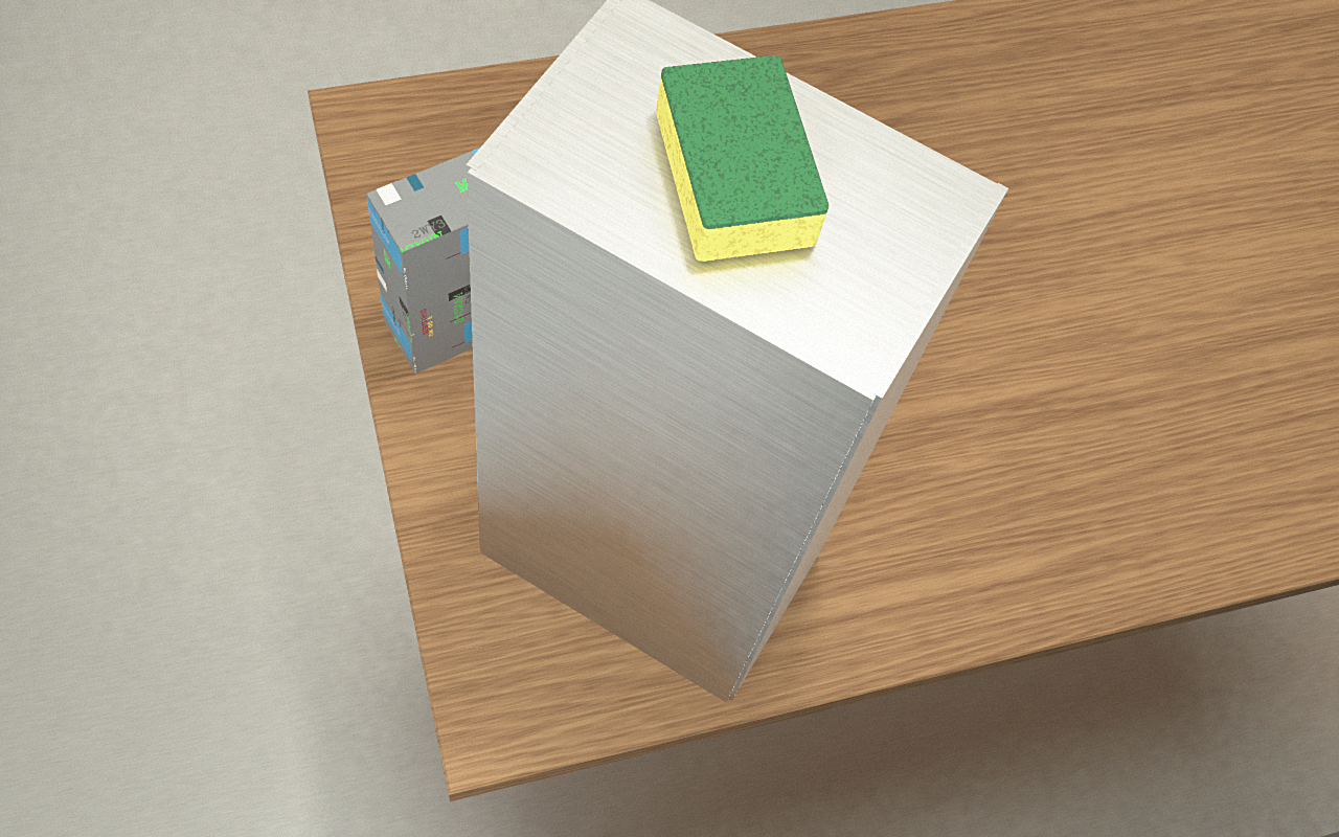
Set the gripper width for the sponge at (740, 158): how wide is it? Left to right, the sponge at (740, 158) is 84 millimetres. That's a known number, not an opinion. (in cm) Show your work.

Real size ≈ 8.4 cm, as given
So the width is 8.4 cm.
